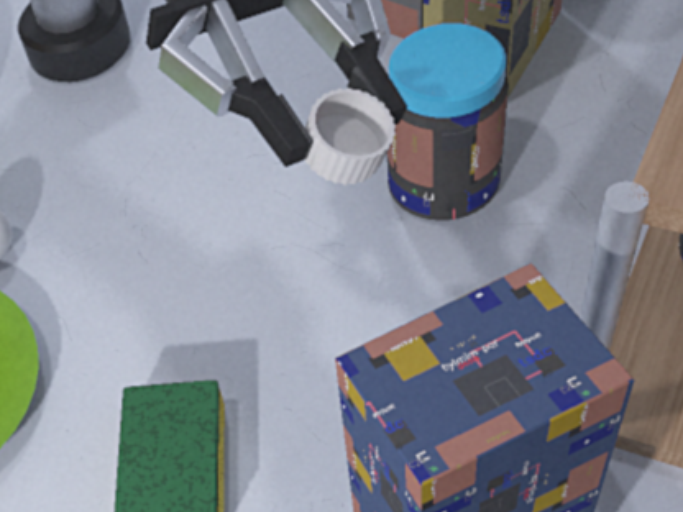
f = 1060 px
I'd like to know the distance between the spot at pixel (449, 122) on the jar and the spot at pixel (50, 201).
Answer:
28.1cm
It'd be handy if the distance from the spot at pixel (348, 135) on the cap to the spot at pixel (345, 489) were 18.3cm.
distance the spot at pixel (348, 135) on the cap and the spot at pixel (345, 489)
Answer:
19.4cm
